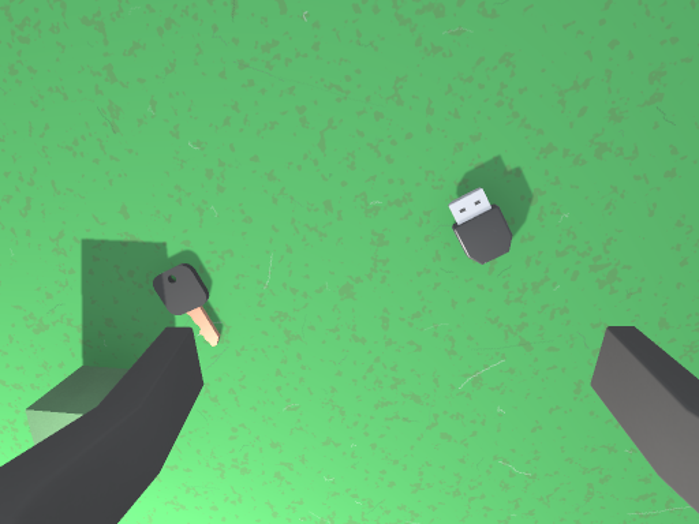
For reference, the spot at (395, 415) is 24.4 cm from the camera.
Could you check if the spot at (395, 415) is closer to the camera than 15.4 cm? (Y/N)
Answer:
N
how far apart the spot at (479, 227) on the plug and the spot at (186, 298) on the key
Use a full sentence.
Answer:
As the crow flies, the spot at (479, 227) on the plug to the spot at (186, 298) on the key is 15.9 cm.
